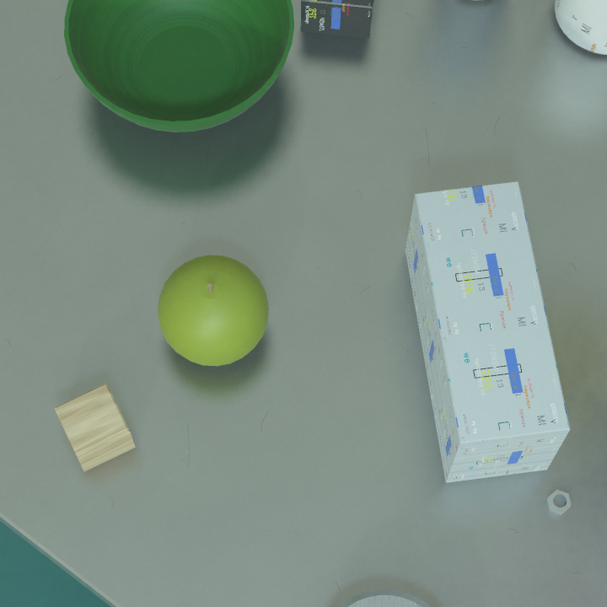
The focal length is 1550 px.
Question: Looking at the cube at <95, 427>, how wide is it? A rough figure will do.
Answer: 3 cm

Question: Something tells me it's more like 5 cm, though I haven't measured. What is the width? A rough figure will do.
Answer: 3 cm

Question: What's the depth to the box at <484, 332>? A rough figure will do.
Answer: 92 cm

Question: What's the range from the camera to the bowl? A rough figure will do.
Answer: 109 cm

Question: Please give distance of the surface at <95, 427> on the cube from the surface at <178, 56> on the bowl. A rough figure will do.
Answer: 28 cm

